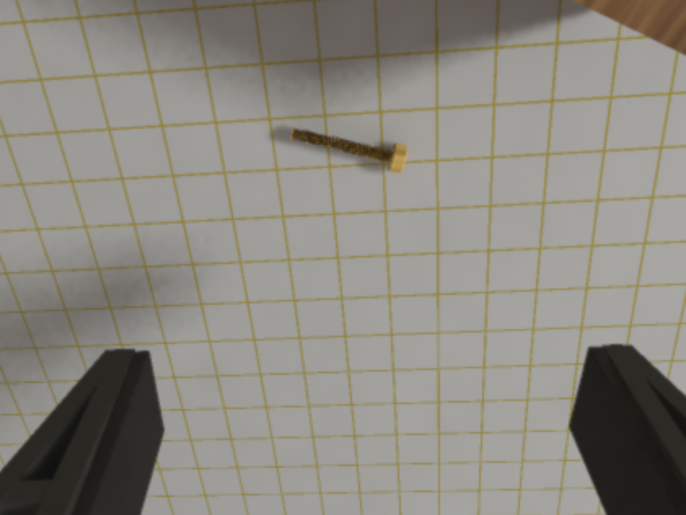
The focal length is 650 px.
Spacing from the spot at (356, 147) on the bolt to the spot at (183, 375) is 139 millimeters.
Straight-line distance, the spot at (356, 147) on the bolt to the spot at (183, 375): 139 millimeters.
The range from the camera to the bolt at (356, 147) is 228 millimeters.
